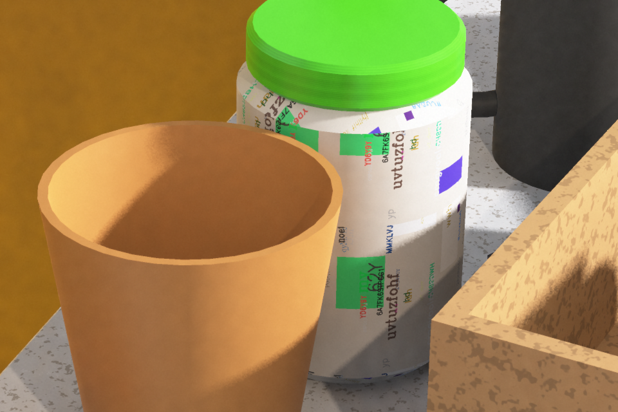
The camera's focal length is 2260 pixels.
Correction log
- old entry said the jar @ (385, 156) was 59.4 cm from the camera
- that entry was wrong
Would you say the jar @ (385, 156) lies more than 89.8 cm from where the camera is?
no

